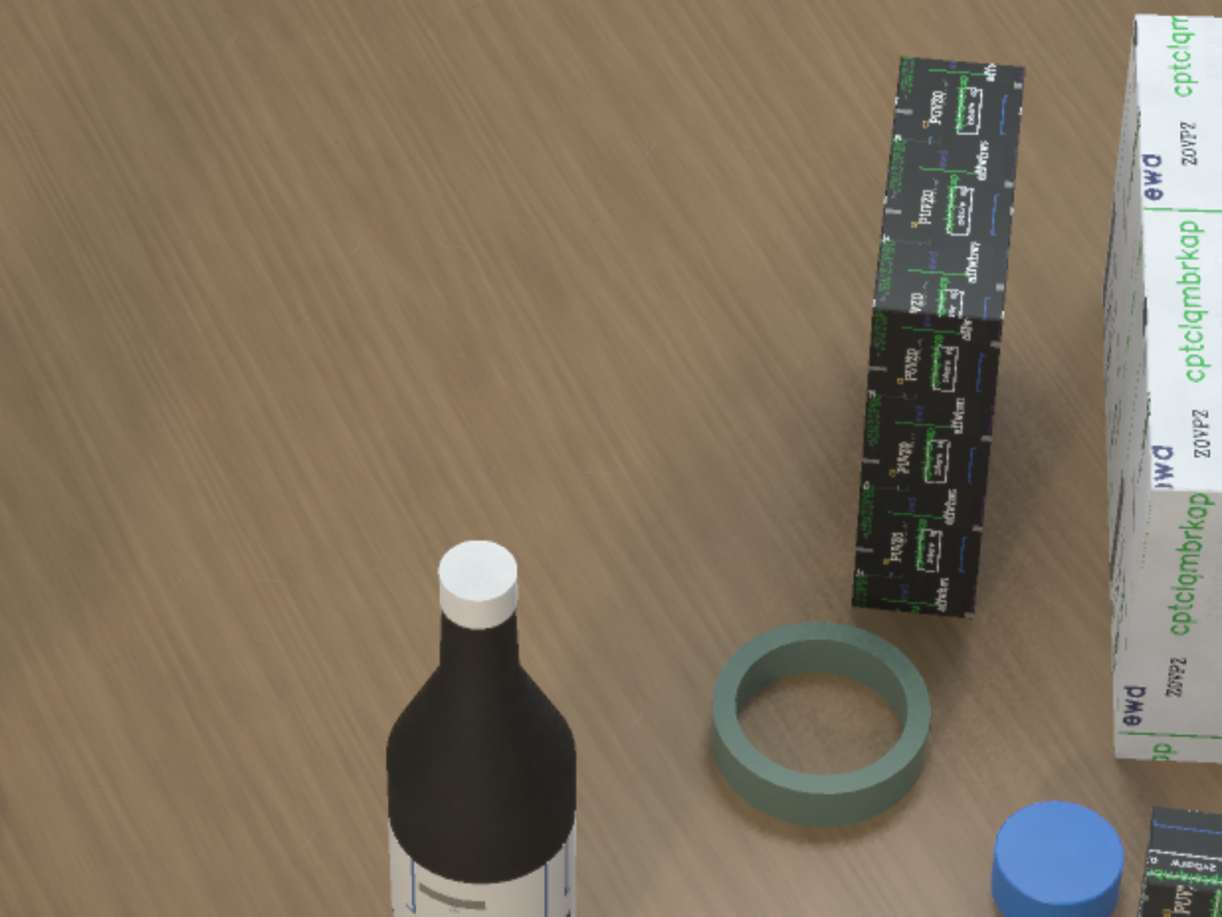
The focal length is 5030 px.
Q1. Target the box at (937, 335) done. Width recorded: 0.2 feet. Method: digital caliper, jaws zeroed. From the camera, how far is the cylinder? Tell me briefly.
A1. 8 feet from the camera.

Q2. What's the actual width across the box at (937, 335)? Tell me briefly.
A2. 0.2 feet wide.

